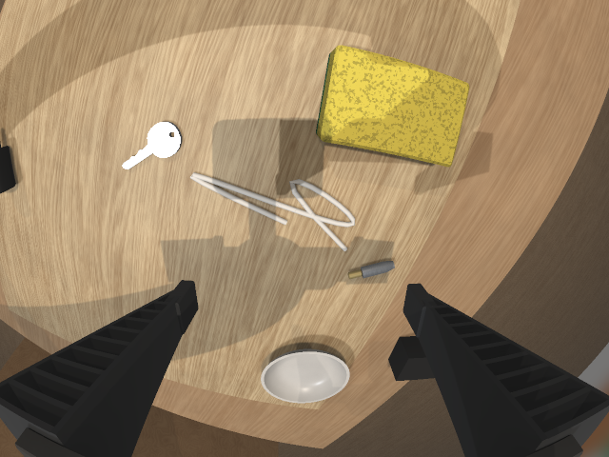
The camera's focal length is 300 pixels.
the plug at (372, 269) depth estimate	0.223 metres
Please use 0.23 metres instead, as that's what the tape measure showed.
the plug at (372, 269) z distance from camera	0.23 metres
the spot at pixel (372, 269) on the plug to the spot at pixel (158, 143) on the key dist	0.185 metres
